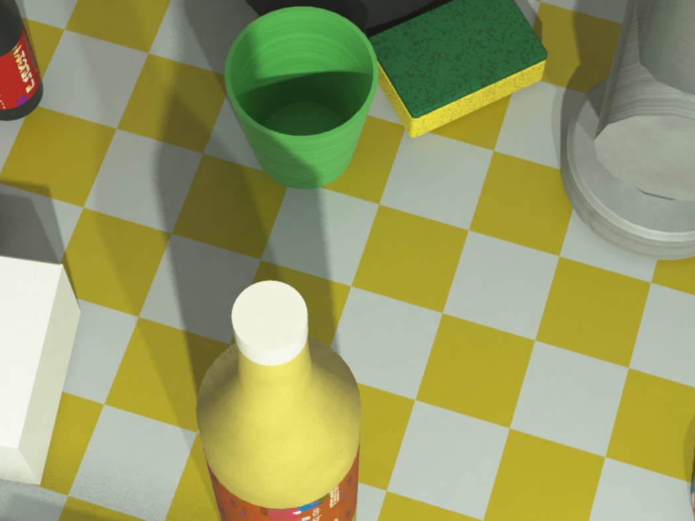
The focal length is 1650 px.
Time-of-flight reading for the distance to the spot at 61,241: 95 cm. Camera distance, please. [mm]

950

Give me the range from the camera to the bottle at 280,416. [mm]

679

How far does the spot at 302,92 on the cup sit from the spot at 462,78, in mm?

95

